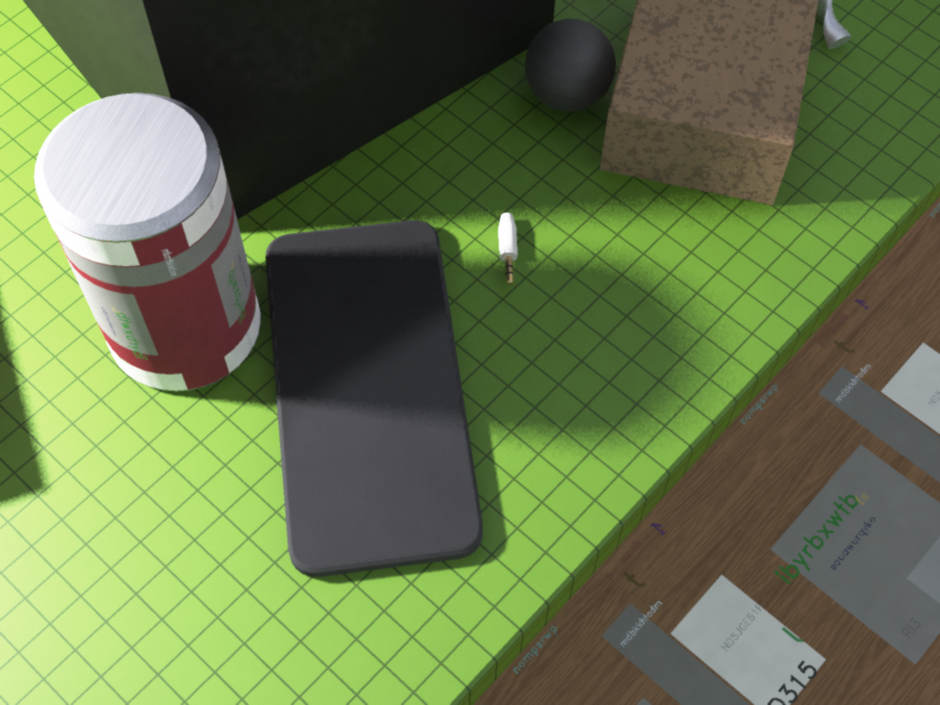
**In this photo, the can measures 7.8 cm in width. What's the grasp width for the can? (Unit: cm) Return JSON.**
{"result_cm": 7.8}

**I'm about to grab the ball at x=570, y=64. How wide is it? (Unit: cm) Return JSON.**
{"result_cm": 5}

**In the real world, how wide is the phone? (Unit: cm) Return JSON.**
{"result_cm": 9.3}

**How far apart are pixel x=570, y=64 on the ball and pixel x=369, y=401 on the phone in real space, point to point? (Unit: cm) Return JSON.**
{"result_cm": 21.9}

